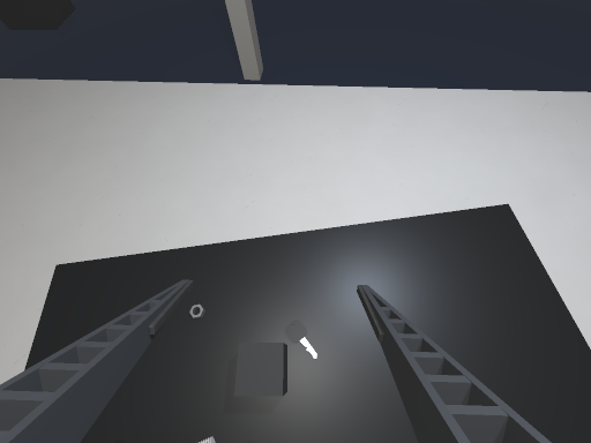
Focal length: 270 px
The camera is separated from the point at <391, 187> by 45 centimetres.
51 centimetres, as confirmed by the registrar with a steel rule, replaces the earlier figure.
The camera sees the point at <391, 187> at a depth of 51 centimetres.
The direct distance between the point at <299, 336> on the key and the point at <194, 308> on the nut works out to 17 centimetres.
